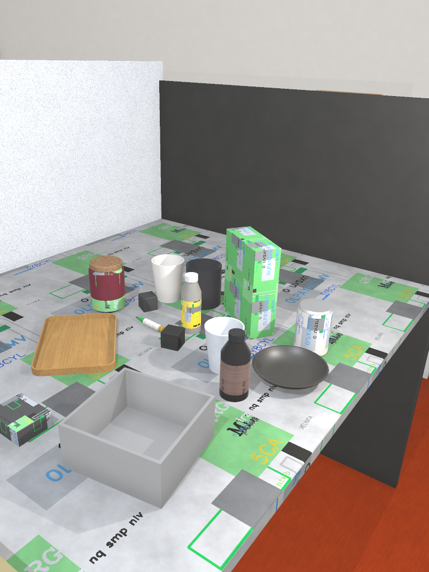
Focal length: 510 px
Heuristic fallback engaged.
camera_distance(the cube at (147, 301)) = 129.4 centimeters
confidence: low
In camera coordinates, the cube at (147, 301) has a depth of 125.7 centimeters.
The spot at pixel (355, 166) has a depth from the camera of 147.2 centimeters.
